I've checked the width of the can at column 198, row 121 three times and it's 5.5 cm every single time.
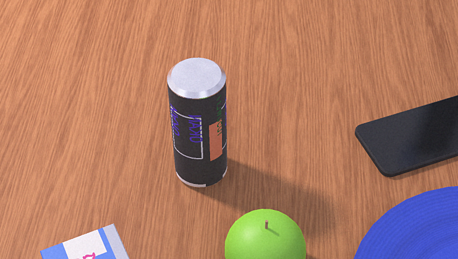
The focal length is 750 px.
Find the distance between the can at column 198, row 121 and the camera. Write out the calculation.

True span = 5.5 cm, as given
Opposite edges: (171, 123), (226, 122)
Span in pixels = sqrt((226 - 171)**2 + (123 - 122)**2) = 55 px
Depth = focal length * true span / span in pixels = 750 * 5.5 / 55 = 75.0 cm
